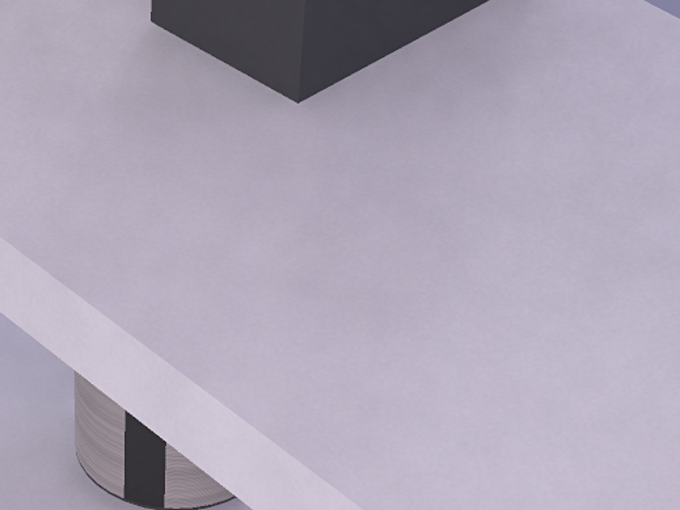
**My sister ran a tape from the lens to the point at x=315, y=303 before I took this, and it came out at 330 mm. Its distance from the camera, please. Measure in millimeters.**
330 mm

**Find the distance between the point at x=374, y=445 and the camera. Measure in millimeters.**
306 mm

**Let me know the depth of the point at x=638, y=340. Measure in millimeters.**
328 mm

